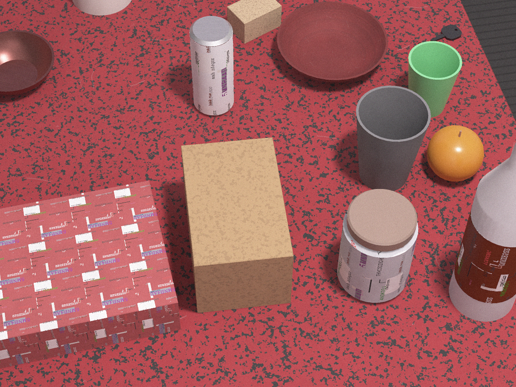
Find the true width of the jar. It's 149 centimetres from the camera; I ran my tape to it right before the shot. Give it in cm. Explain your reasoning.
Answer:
Depth ≈ 149.0 cm (from the question)
Opposite edges: (341, 241), (413, 250)
Apparent span = √((413 - 341)² + (250 - 241)²) = 73 px
Focal length ≈ 1040 px
True span = depth × apparent span / focal length = 149.0 × 73 / 1040 = 10.5 cm
